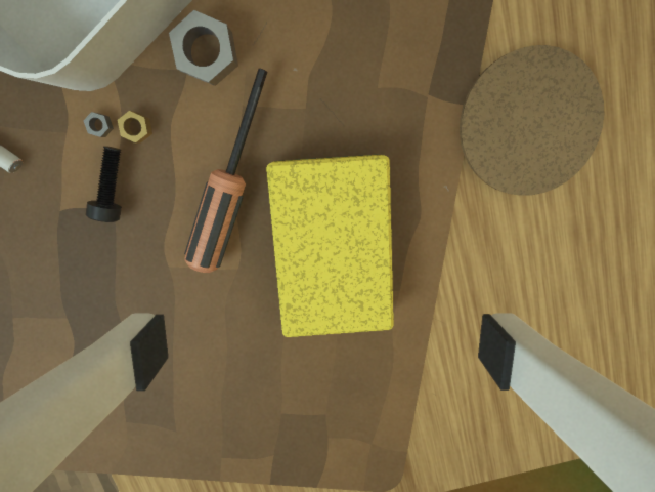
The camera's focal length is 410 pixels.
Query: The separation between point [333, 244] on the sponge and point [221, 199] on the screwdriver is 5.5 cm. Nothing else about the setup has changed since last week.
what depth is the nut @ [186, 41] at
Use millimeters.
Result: 178 millimetres
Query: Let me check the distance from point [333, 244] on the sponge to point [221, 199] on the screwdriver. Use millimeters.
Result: 55 millimetres
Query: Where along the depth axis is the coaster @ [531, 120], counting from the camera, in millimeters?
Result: 196 millimetres
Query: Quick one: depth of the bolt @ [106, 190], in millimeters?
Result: 191 millimetres
